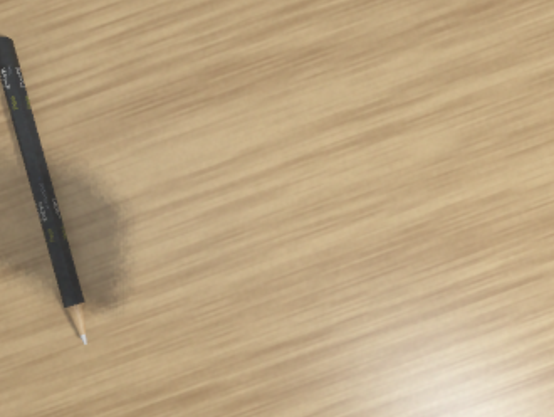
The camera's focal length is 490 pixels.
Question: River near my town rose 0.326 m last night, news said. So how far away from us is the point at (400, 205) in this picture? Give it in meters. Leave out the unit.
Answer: 0.207

